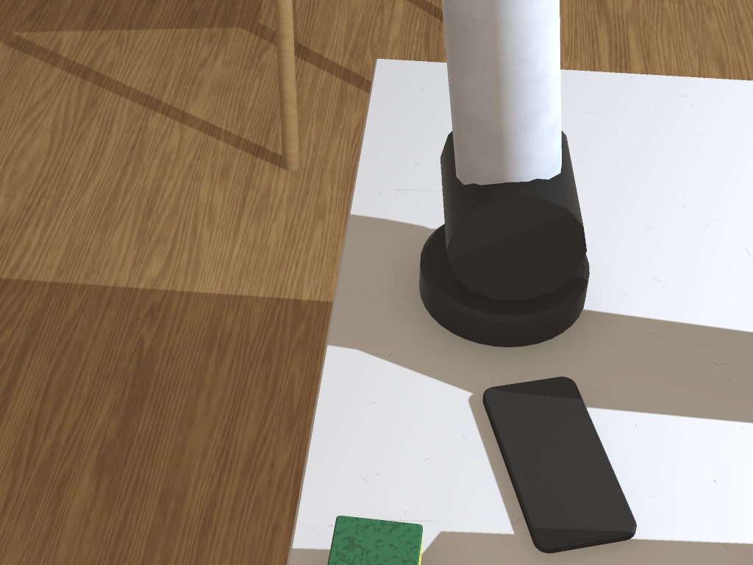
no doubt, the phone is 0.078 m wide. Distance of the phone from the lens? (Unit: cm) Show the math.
True size = 7.8 cm (given)
Endpoints: (511, 480), (603, 447)
Apparent size = sqrt((603 - 511)^2 + (480 - 447)^2) = 98 px
Focal length: about 1300 px
Distance from the camera = focal length * true size / apparent size = 1300 * 7.8 / 98 = 103.5 cm
